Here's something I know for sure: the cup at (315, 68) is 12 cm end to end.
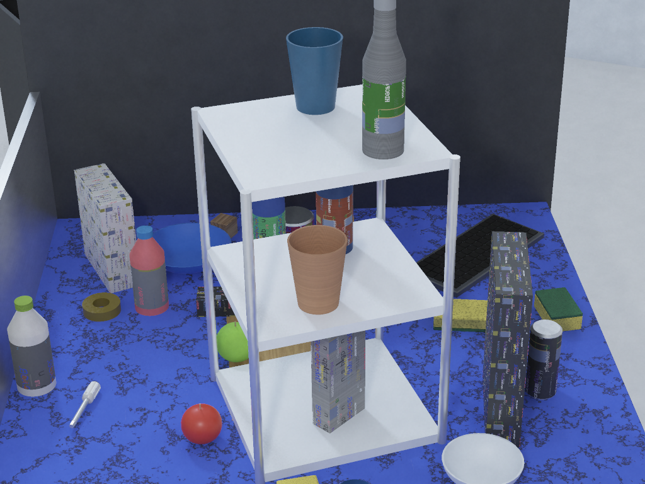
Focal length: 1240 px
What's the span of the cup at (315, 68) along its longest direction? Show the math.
Physical size = 12.0 cm (as stated)
There's nothing to calculate: the length is 12.0 cm.
